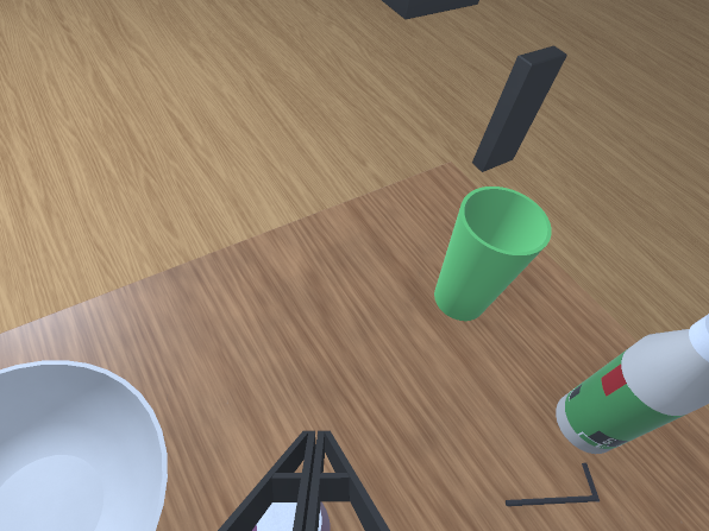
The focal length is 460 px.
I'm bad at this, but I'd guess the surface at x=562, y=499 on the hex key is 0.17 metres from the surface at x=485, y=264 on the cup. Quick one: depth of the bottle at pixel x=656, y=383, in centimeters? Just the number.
28.5
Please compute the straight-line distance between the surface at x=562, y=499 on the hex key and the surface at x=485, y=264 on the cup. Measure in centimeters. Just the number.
18.1
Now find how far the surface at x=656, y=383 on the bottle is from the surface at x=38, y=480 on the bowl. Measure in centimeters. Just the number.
40.2
